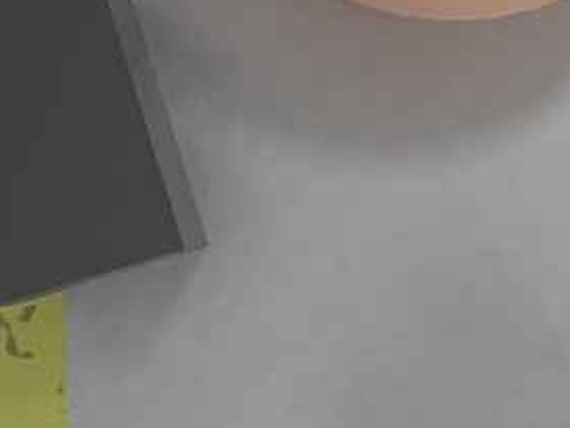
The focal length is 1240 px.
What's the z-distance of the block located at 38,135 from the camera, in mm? 213 mm
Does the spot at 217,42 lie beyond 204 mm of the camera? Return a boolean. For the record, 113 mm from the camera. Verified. false
